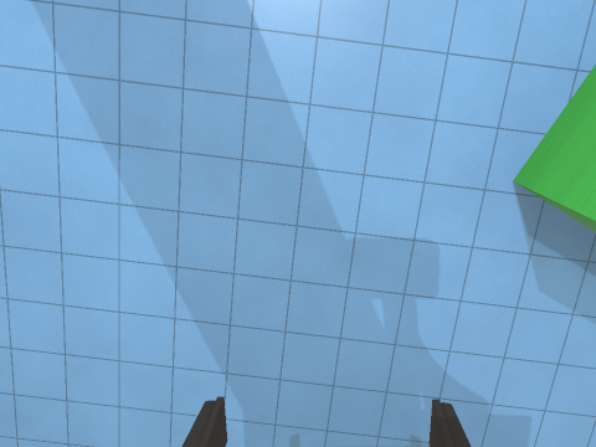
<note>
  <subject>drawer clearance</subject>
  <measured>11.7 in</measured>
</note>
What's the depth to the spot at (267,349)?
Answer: 8.7 in
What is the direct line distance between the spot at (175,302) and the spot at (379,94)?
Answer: 5.1 in
